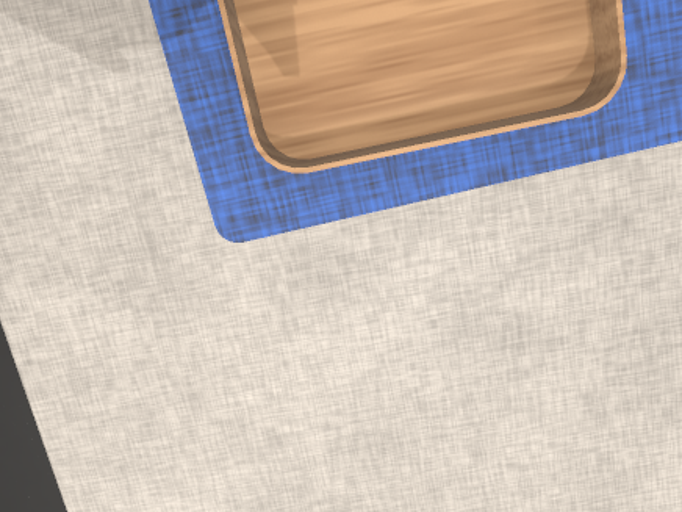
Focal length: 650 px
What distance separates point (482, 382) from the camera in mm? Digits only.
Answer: 366
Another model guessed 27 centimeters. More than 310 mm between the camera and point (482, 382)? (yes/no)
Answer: Yes
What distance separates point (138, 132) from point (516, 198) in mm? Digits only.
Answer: 198
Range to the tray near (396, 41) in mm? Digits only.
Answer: 313
